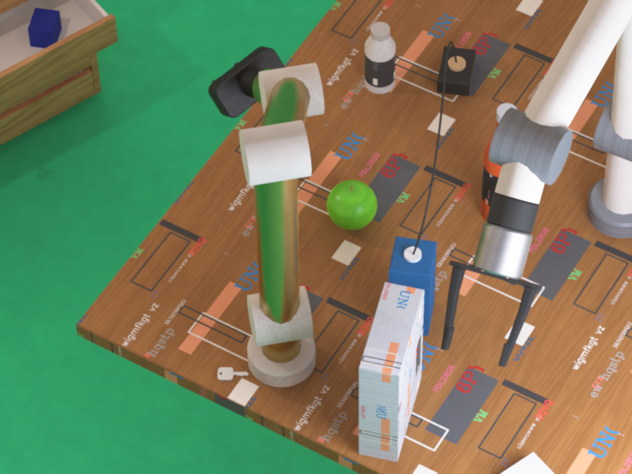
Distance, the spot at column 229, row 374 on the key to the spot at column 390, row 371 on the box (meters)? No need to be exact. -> 0.3 m
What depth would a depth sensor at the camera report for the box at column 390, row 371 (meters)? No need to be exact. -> 3.4 m
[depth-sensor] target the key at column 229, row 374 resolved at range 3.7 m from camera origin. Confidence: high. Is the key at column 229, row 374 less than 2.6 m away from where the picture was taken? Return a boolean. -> false
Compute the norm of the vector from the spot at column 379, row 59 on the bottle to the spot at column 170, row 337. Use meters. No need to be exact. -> 0.6 m
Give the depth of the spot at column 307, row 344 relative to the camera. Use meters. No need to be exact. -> 3.7 m
